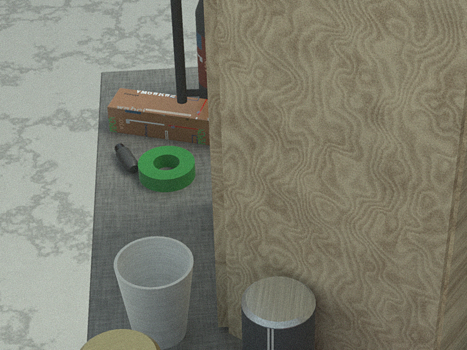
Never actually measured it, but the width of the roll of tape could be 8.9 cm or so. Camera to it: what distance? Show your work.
Physical size ~ 6.7 cm
Edge pixels: (138, 170), (195, 167)
Apparent size = sqrt((195 - 138)**2 + (170 - 167)**2) = 57 px
Focal length ~ 1090 px
Distance = focal length * physical size / apparent size = 1090 * 6.7 / 57 = 128.1 cm
